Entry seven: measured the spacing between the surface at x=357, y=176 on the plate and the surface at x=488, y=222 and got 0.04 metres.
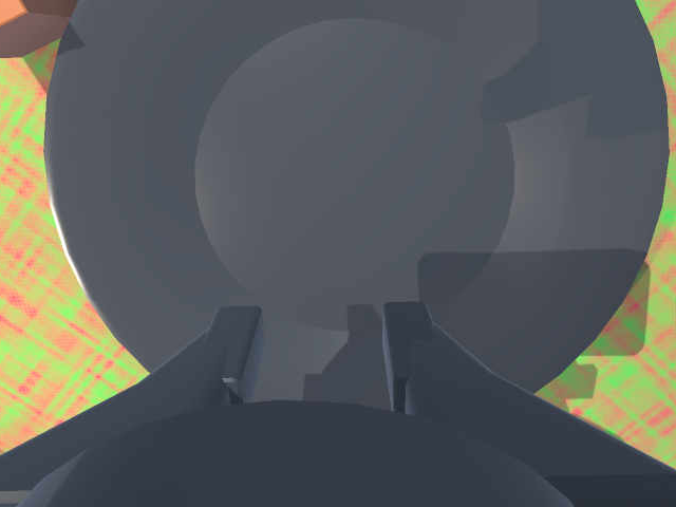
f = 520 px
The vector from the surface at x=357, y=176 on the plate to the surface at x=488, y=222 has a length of 0.04 metres.
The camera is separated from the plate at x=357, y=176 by 0.15 metres.
